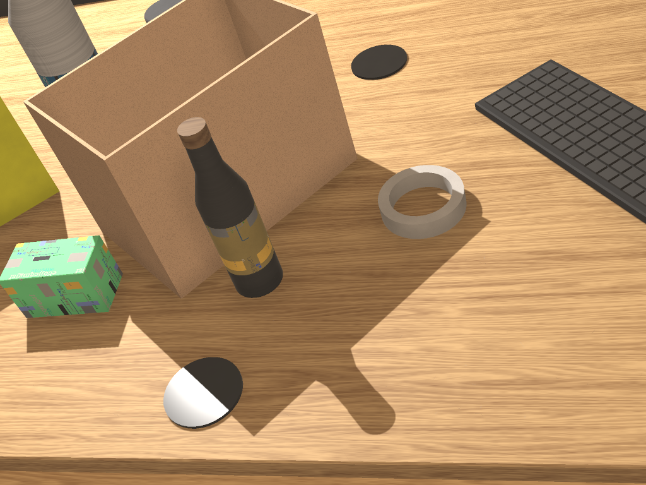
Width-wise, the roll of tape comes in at 101 mm.
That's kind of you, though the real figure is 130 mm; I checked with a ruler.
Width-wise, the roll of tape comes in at 130 mm.
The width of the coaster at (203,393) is 111 mm.
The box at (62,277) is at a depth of 1239 mm.
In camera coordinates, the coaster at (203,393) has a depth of 1124 mm.
